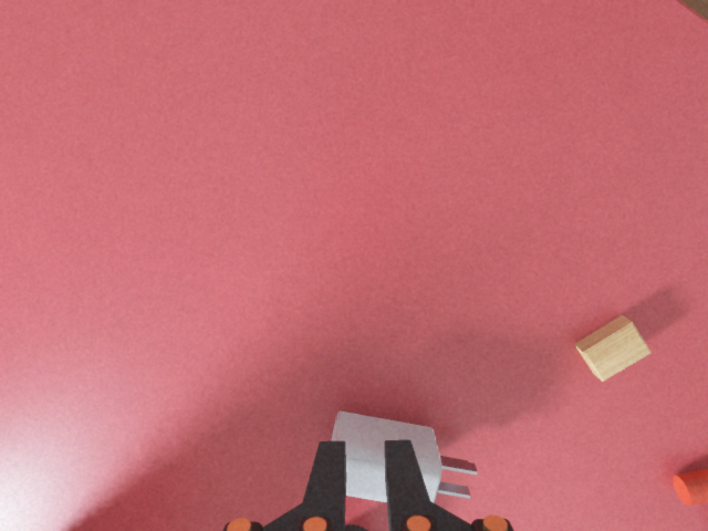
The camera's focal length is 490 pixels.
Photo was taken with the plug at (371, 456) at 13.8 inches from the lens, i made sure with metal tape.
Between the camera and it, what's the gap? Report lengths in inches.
13.8 inches, going by the figure you gave.

